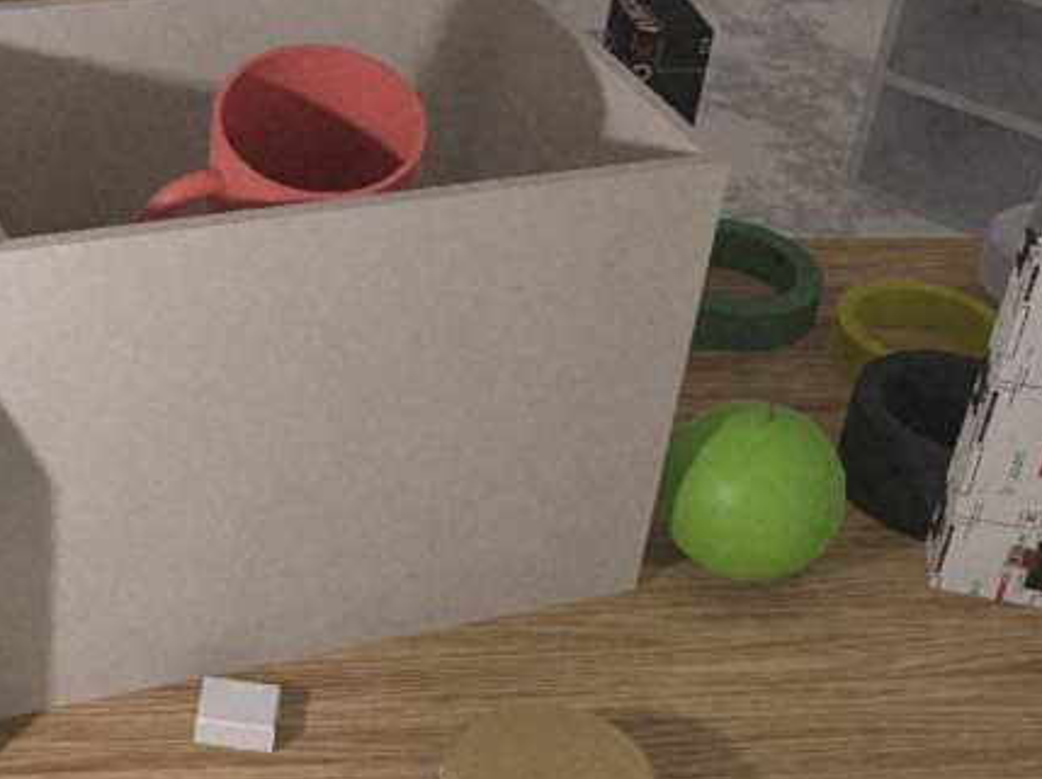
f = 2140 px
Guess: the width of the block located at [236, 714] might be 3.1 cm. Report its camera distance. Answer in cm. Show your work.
True span ≈ 3.0 cm
Endpoints: (200, 709), (275, 719)
Span in the image = √((275 − 200)² + (719 − 709)²) = 76 px
Distance = focal length × true span / span in the image = 2140 × 3.0 / 76 = 84.5 cm
